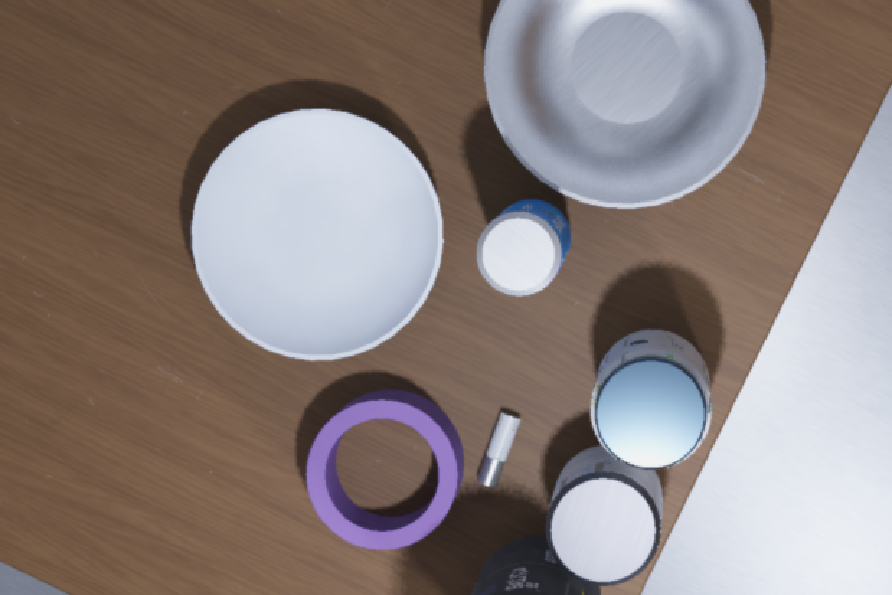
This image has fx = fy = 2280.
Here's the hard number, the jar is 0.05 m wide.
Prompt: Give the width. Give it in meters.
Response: You said it's 0.05 m.

